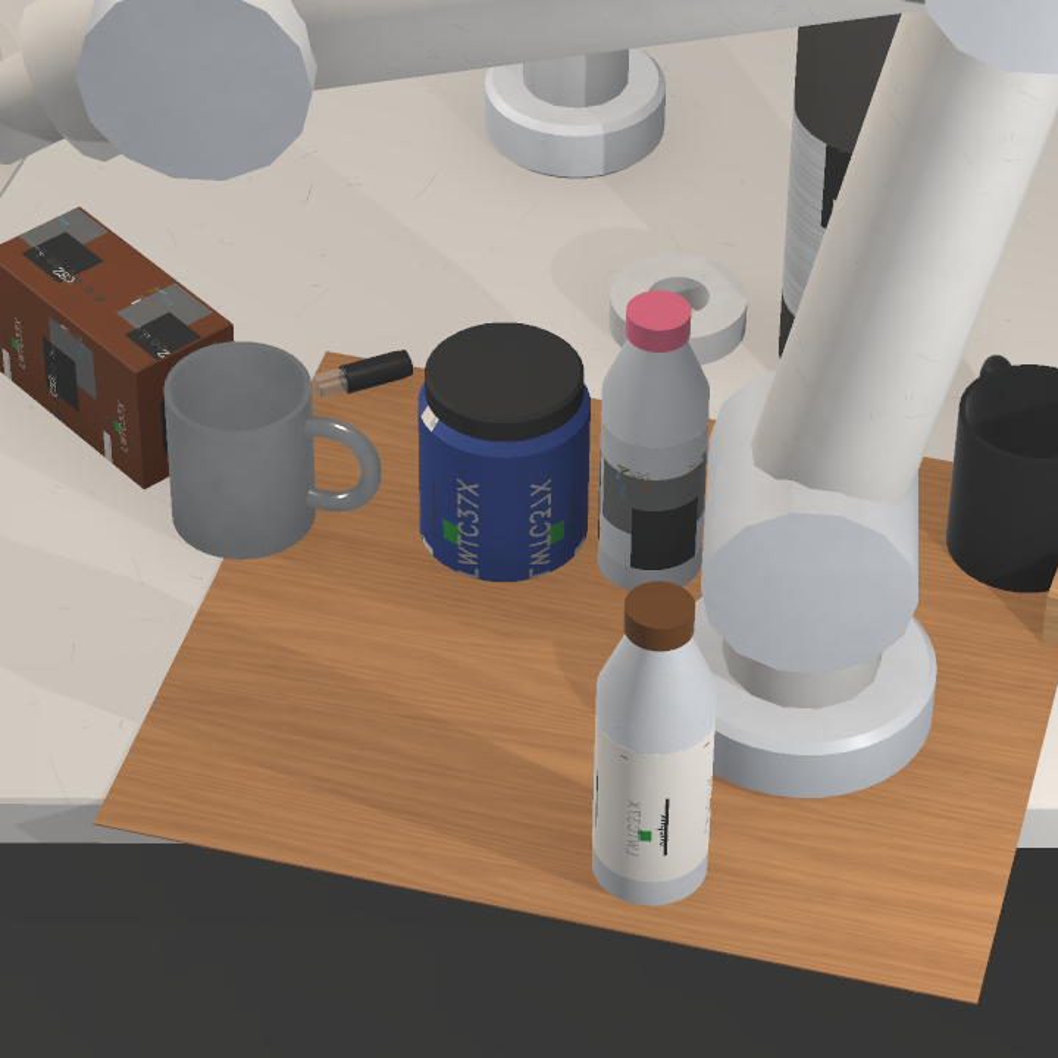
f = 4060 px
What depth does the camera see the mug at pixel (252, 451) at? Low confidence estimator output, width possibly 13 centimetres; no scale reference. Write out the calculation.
True span ≈ 9.7 cm
Edges: (168, 455), (368, 441)
Span in the image = sqrt((368 - 168)^2 + (455 - 441)^2) = 200 px
Distance from the camera = focal length * true span / span in the image = 4060 * 9.7 / 200 = 196.9 cm
